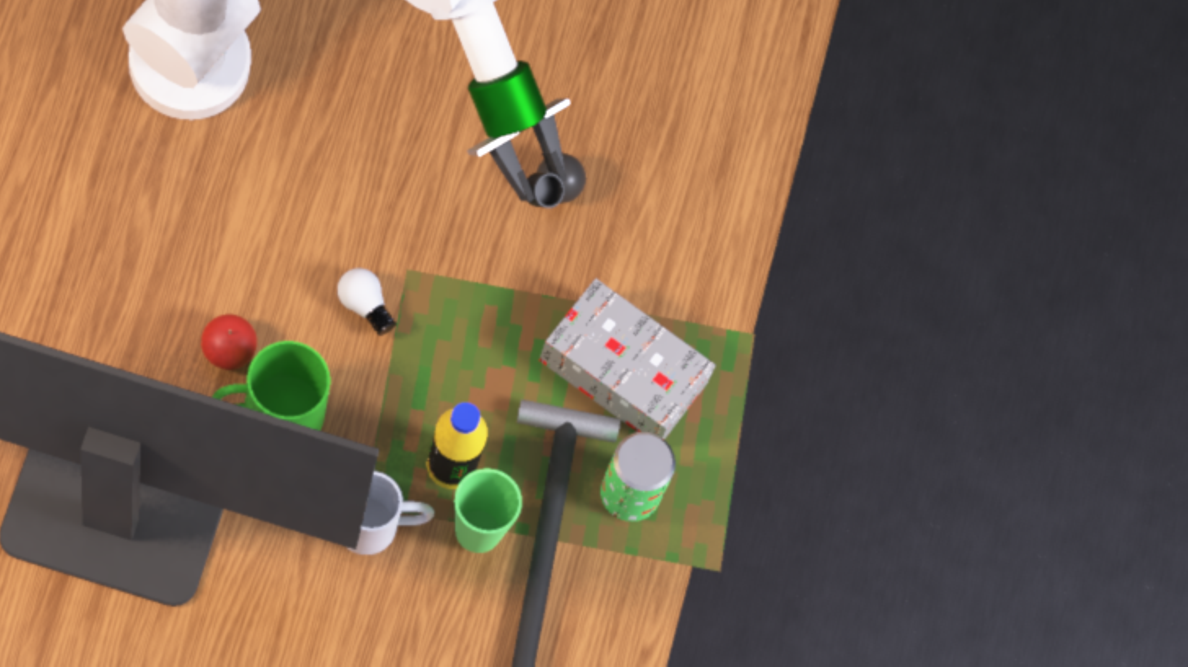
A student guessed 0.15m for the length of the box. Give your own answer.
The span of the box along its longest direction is 0.17m.
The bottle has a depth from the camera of 3.91m.
